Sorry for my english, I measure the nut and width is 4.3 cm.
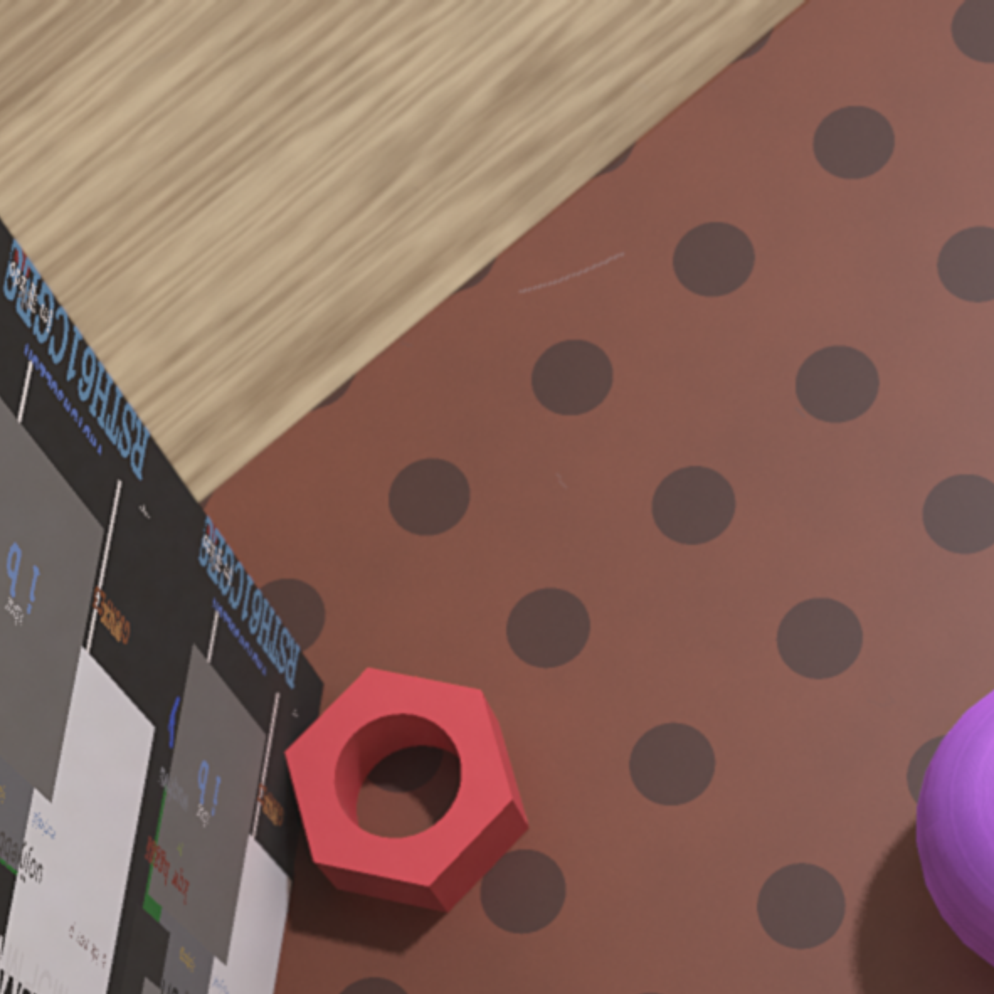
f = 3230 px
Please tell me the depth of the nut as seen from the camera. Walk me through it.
Actual span = 4.3 cm (from the question)
Edge pixels: (326, 873), (489, 706)
Span in the image = √((489 - 326)² + (873 - 706)²) = 233 px
Distance = focal length · actual span / span in the image = 3230 · 4.3 / 233 = 59.6 cm
